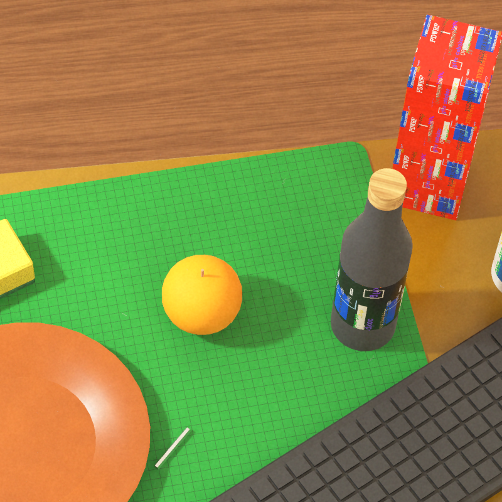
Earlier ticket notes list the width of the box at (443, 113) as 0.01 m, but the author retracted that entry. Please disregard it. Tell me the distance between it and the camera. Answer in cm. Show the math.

Physical size ≈ 6.8 cm
Edge pixels: (403, 107), (479, 126)
Size in pixels = sqrt((479 - 403)^2 + (126 - 107)^2) = 78 px
Focal length ≈ 1760 px
Depth = focal length * physical size / size in pixels = 1760 * 6.8 / 78 = 153.4 cm
